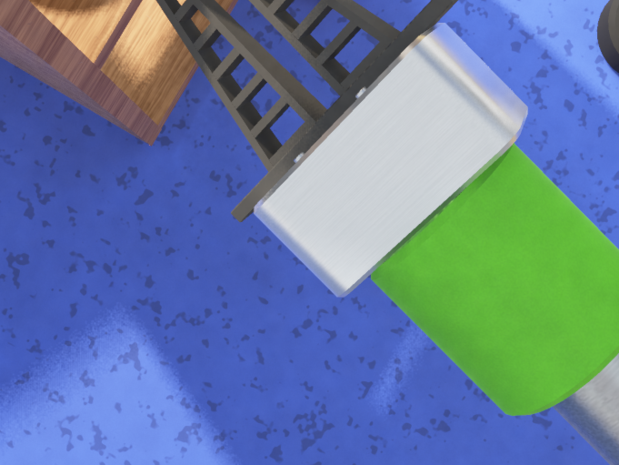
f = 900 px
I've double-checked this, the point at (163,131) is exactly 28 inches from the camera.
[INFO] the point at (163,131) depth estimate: 28 inches.
